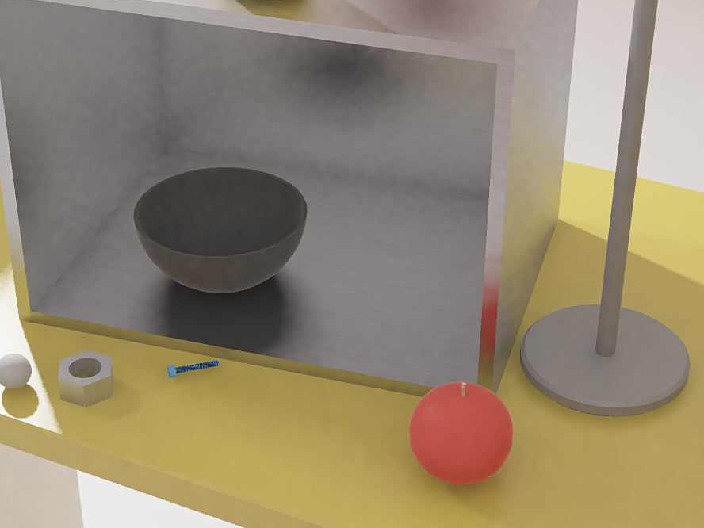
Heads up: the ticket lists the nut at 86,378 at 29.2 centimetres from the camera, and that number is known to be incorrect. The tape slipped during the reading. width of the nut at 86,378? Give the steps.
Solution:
Distance from the camera ≈ 113.8 cm
Edges: (59, 381), (112, 376)
Size in pixels = √((112 - 59)² + (381 - 376)²) = 53 px
Focal length ≈ 1530 px
Physical size = distance from the camera × size in pixels / focal length = 113.8 × 53 / 1530 = 3.9 cm
